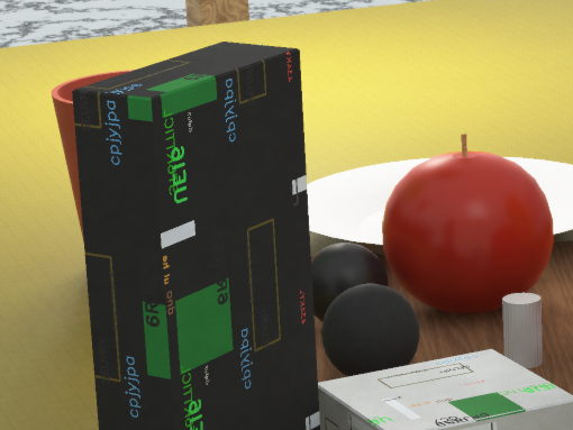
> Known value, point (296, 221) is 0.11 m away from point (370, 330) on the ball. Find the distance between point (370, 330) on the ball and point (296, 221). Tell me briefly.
Straight-line distance, point (370, 330) on the ball to point (296, 221): 0.11 m.
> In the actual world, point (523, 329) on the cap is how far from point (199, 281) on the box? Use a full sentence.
The Euclidean distance from point (523, 329) on the cap to point (199, 281) on the box measures 0.213 m.
